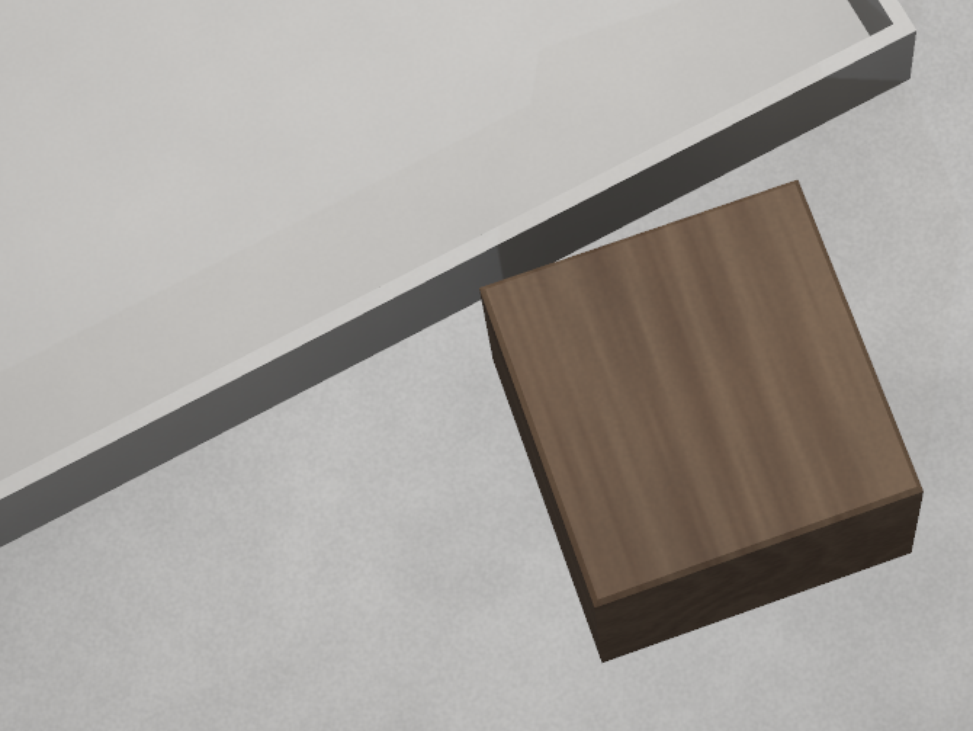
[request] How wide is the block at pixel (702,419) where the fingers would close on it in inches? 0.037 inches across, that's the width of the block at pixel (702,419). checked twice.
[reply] 0.037 inches can't be right. It looks like about 2.1 inches.
